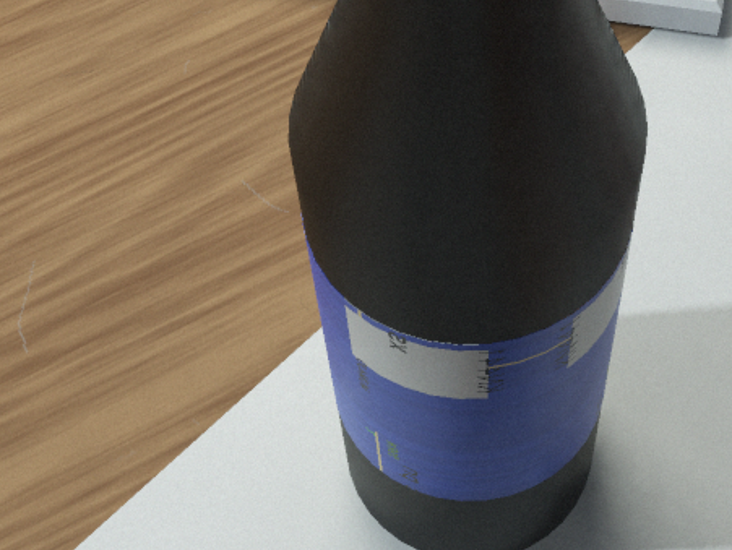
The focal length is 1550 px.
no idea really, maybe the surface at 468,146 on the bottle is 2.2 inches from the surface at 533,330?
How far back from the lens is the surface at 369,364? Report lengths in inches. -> Roughly 11.3 inches
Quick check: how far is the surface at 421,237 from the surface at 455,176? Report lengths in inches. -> Roughly 0.5 inches
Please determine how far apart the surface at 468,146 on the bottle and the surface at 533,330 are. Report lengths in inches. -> Roughly 1.9 inches
